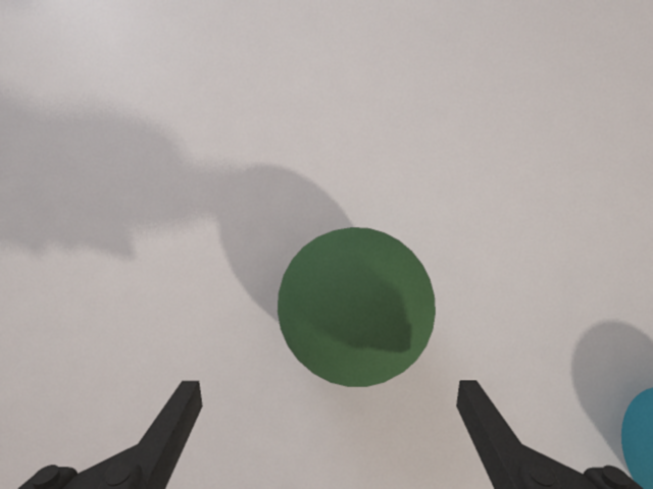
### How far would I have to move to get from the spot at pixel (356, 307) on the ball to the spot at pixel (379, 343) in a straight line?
15 mm

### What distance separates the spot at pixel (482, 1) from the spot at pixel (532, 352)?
I'd say 233 mm.

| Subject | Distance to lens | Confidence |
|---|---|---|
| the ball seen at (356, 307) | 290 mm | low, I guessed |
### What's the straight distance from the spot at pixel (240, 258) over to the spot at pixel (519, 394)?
Approximately 160 mm.

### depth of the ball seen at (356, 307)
That's 122 mm.

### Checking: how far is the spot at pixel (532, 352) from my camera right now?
Close to 195 mm.

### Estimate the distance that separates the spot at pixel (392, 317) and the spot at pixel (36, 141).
Straight line: 193 mm.

